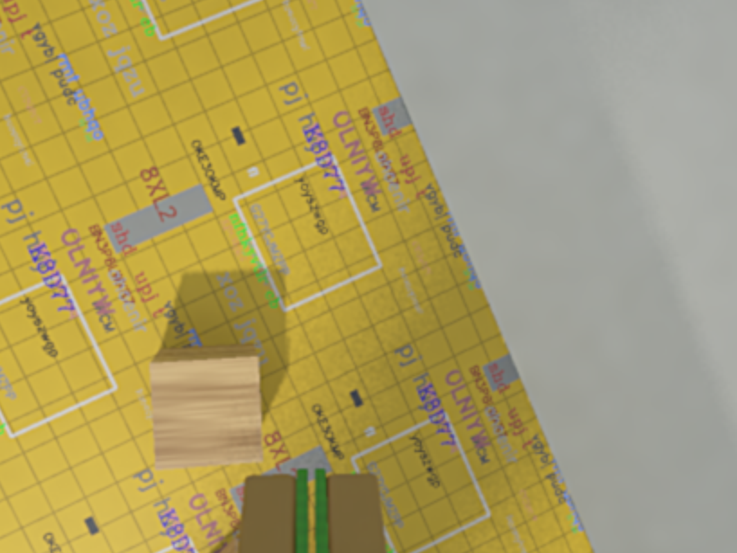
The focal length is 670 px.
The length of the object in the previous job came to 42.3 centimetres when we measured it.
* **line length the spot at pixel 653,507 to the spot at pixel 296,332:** 118.8 centimetres
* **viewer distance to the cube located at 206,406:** 32 centimetres
